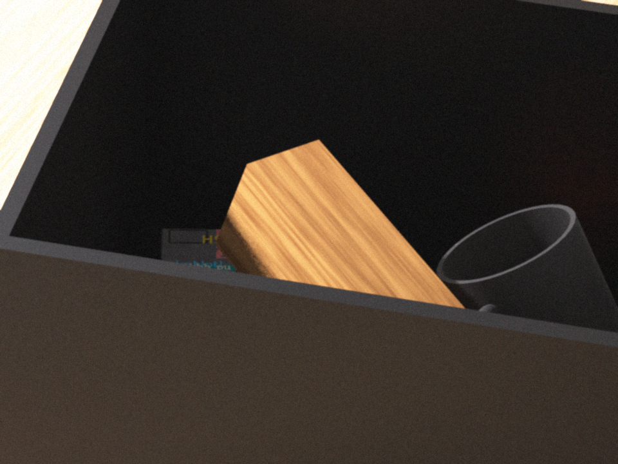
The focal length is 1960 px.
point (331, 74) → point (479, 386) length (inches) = 12
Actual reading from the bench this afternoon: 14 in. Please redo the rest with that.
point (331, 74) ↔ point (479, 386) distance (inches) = 14
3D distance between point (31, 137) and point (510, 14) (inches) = 18
